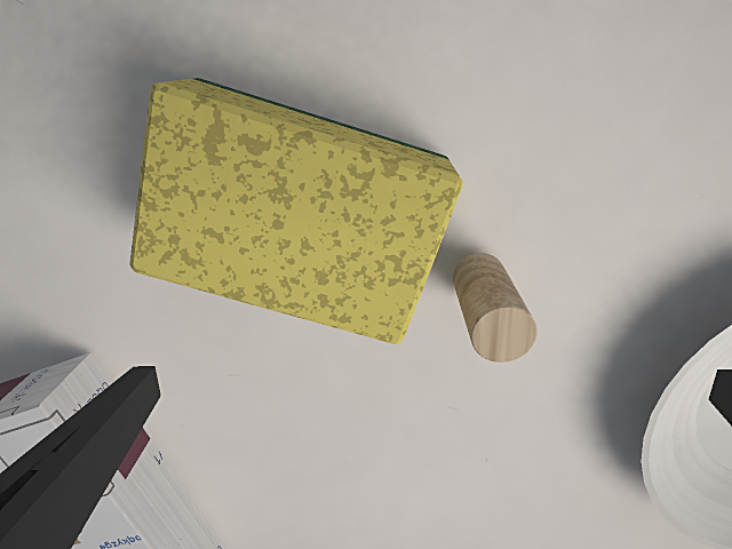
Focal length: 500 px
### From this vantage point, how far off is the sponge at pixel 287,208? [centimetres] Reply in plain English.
About 15 centimetres from the camera.

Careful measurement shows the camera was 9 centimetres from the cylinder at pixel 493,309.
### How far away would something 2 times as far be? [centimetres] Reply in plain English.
Going by the figure you gave, it's 18 centimetres.

